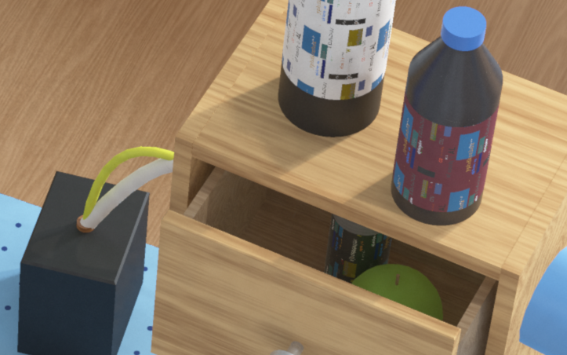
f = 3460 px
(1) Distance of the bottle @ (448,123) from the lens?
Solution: 2.4 meters
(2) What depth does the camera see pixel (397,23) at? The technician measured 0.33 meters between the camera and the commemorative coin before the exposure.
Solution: 4.5 meters
